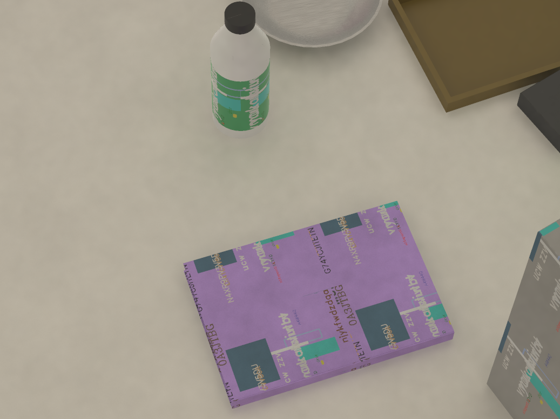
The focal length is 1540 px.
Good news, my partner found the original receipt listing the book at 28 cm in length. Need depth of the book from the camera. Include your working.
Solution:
Actual size ≈ 28.0 cm (given)
Endpoints: (206, 336), (425, 267)
Size in pixels = √((425 - 206)² + (336 - 267)²) = 230 px
Depth = focal length × actual size / size in pixels = 1540 × 28.0 / 230 = 187.5 cm
